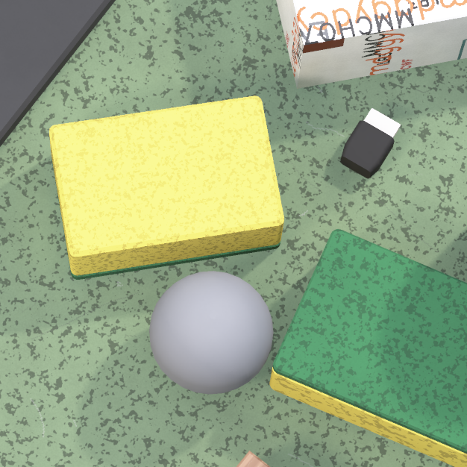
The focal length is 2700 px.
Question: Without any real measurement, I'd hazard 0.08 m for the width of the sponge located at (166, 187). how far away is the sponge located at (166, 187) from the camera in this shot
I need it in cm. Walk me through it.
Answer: Actual span ~ 10.0 cm
Opposite edges: (59, 203), (274, 169)
Span in the image = sqrt((274 - 59)**2 + (203 - 169)**2) = 218 px
Depth = focal length * actual span / span in the image = 2700 * 10.0 / 218 = 123.9 cm
